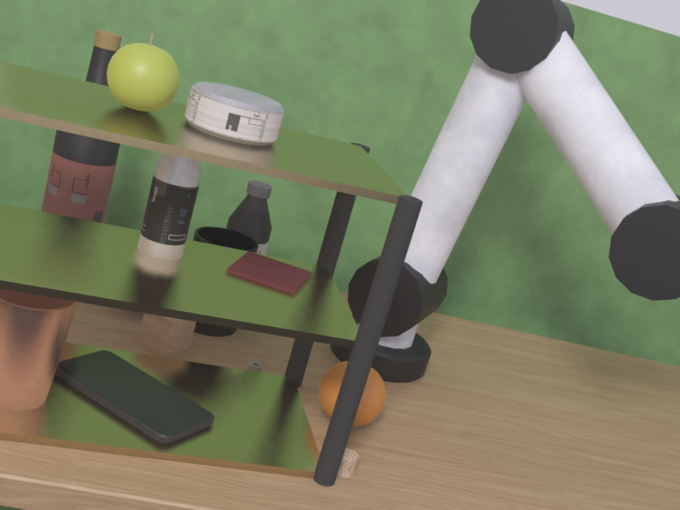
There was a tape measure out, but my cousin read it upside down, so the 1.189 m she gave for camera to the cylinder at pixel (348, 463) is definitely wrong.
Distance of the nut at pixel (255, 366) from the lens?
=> about 1.012 m
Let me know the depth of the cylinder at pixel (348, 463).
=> about 0.85 m
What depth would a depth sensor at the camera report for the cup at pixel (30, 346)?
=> about 0.77 m
